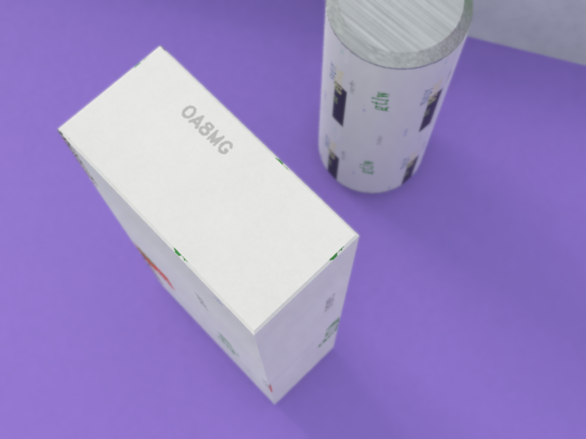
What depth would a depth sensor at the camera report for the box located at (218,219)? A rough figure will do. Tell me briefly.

About 8 in from the camera.

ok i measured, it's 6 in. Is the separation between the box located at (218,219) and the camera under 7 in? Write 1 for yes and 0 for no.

1

